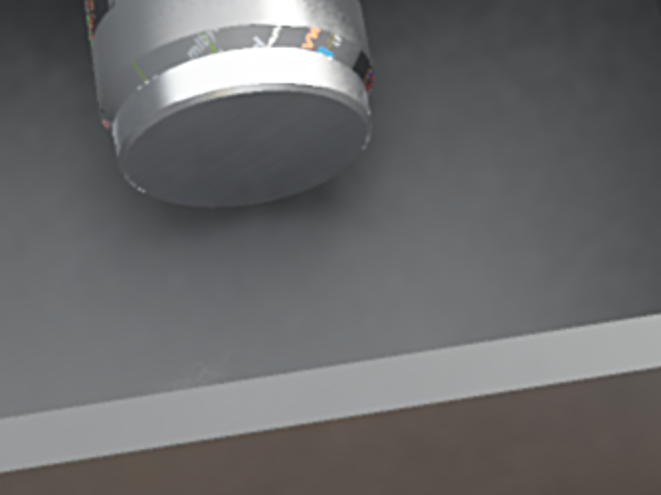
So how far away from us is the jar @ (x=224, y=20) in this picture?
Around 67 cm.
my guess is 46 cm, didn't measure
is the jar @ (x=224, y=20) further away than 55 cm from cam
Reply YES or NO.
YES
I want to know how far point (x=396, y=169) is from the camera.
Estimated at 74 cm.
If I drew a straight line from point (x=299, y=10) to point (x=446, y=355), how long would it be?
I get 17 cm.
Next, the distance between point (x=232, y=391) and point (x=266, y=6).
Looks like 17 cm.
